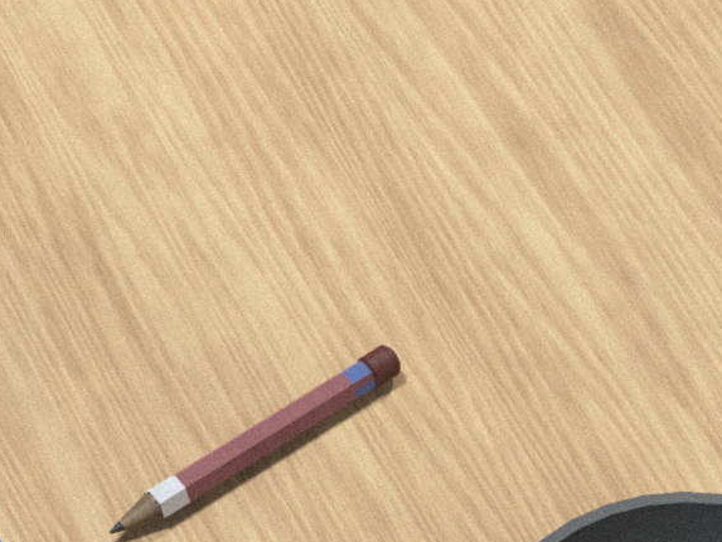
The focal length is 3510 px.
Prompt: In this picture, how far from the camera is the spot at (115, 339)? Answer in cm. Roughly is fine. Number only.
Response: 89

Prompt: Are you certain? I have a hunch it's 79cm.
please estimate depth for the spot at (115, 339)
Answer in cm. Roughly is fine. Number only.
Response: 89

